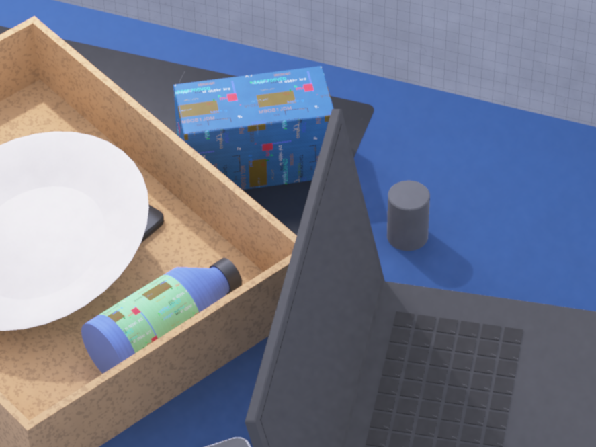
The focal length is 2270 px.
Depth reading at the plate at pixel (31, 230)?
About 2.02 m.
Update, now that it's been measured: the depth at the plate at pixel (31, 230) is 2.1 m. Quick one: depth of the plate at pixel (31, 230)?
2.1 m.
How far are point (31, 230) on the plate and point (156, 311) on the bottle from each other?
About 0.19 m.
